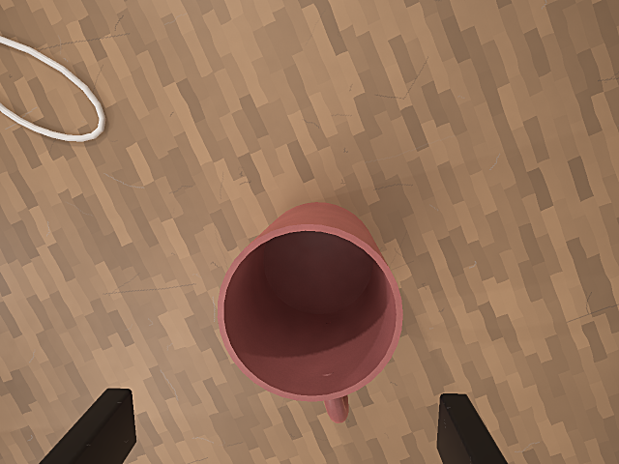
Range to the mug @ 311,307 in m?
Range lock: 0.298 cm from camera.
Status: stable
Roughly 0.298m. The 0.298 cm figure must have the wrong number or unit.
